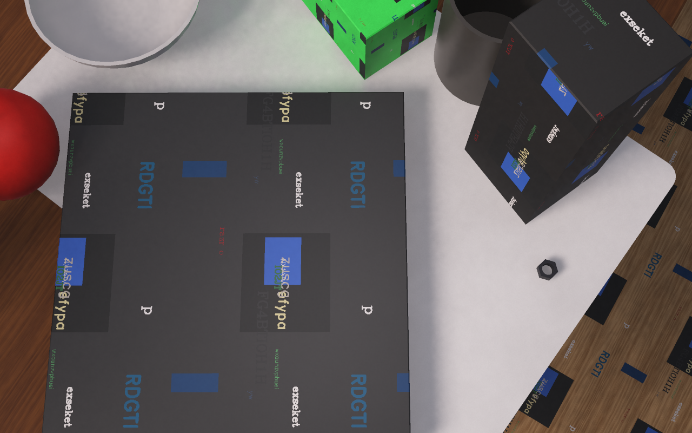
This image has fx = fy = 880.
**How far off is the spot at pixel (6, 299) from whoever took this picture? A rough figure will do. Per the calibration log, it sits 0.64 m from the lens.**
The depth is 0.64 m.

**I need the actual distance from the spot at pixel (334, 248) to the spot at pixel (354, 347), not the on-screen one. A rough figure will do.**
I get 0.07 m.

